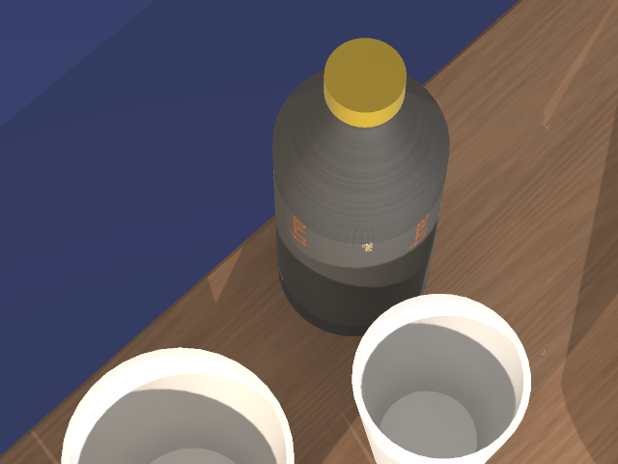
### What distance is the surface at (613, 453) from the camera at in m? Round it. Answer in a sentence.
The depth of the surface at (613, 453) is 0.85 m.

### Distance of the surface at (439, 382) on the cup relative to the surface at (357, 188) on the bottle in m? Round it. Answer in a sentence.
The vector from the surface at (357, 188) on the bottle to the surface at (439, 382) on the cup has a length of 0.15 m.

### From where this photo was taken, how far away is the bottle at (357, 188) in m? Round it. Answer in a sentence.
The distance from the camera to the bottle at (357, 188) is 0.73 m.

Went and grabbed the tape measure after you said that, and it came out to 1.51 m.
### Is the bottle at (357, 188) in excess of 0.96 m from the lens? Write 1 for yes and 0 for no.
1

